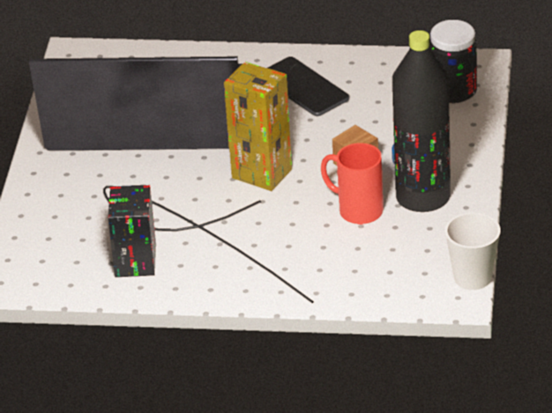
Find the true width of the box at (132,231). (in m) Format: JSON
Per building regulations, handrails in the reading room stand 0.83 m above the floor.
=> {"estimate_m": 0.07}
